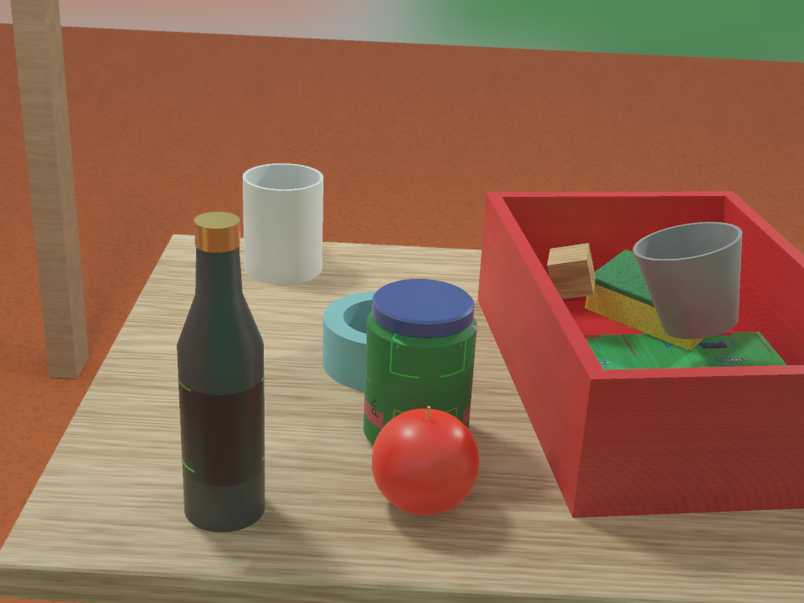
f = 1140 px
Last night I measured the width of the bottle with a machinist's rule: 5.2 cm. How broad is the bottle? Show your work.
True size ≈ 5.2 cm (as stated)
There's nothing to calculate: the width is 5.2 cm.
